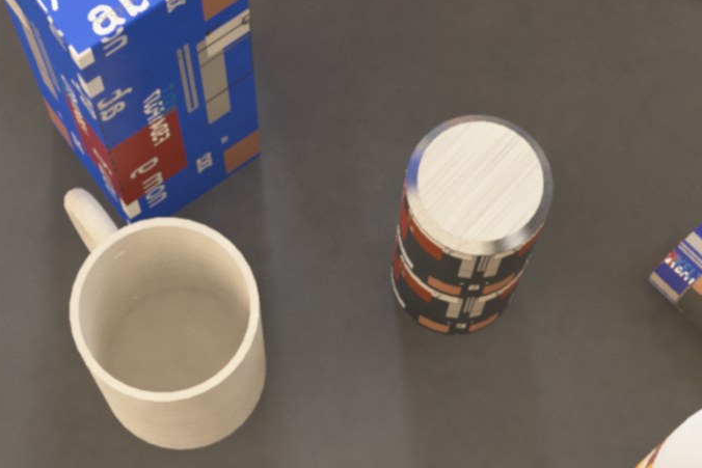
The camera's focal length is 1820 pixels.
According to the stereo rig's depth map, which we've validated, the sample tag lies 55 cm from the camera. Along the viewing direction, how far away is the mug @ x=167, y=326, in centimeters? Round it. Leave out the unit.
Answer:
77
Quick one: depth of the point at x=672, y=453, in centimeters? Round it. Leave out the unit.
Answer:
62
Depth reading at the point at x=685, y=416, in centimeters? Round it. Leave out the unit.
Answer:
77
